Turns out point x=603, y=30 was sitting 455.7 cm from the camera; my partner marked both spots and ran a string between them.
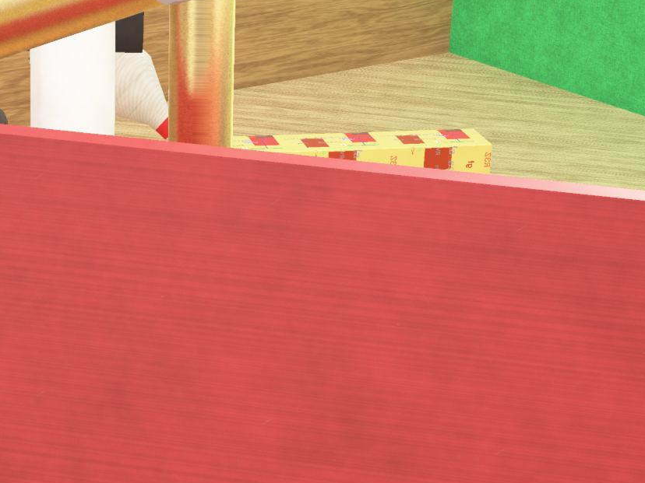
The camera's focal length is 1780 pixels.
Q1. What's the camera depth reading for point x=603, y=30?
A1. 455.7 cm

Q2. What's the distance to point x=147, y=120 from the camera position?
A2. 165.2 cm

